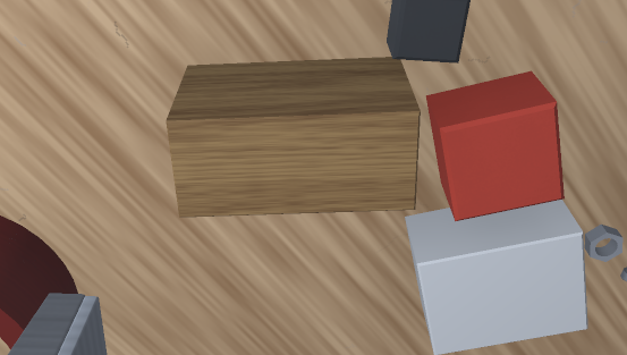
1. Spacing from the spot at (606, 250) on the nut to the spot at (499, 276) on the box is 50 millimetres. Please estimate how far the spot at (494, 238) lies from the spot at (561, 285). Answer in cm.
2.4
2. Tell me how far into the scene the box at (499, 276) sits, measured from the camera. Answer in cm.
21.4
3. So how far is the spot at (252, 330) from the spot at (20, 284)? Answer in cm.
8.2
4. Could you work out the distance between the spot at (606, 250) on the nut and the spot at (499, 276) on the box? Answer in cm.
5
